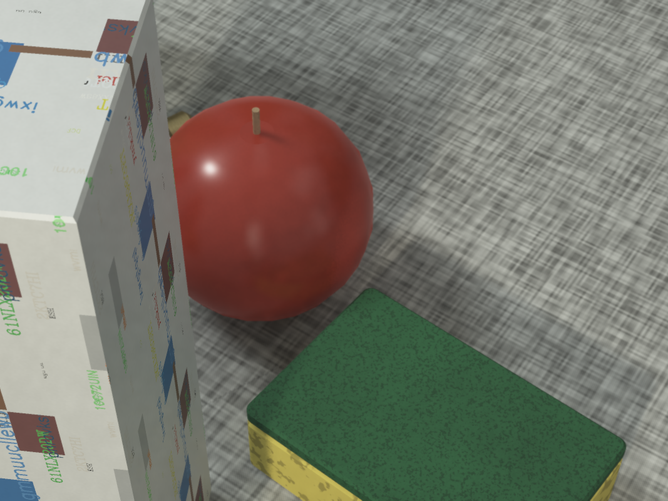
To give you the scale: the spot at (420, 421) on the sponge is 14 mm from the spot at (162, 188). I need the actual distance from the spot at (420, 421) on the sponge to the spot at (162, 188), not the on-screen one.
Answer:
It looks closer to 14.3 centimetres, so I'd double-check that 14 mm.
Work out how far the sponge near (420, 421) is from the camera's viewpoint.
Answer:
40.9 centimetres
